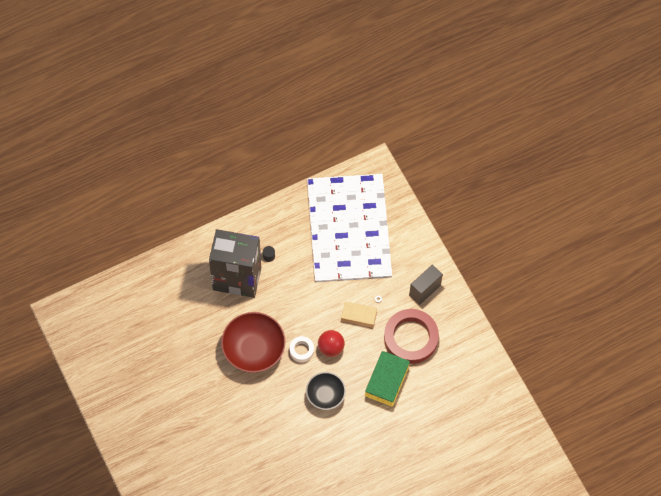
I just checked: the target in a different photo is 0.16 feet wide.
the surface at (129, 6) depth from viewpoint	16.9 feet
